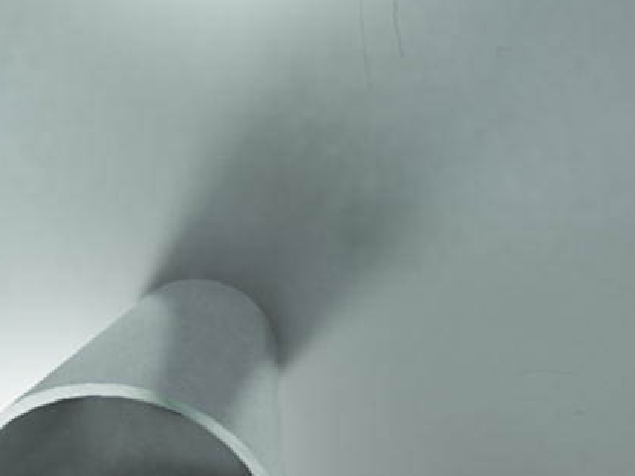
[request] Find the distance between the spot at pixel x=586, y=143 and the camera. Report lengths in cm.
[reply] 25.9
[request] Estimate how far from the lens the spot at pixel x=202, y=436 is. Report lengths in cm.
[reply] 28.2
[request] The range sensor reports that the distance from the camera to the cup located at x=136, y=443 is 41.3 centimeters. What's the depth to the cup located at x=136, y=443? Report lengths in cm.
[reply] 41.3
